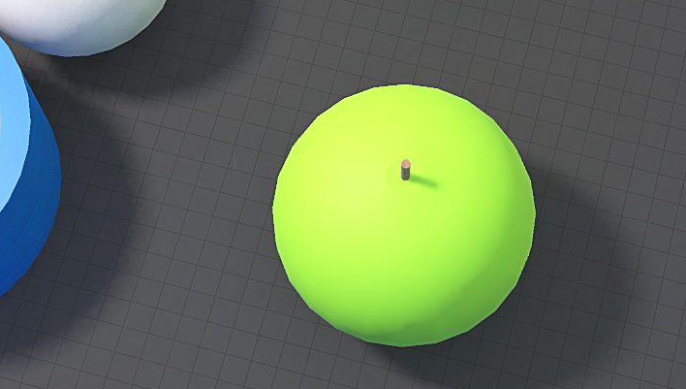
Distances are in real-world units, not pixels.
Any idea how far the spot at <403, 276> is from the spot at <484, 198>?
3.1 centimetres

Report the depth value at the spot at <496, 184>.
44.3 centimetres

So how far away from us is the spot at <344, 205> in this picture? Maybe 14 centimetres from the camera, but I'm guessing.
43.8 centimetres

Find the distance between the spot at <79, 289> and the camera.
50.1 centimetres

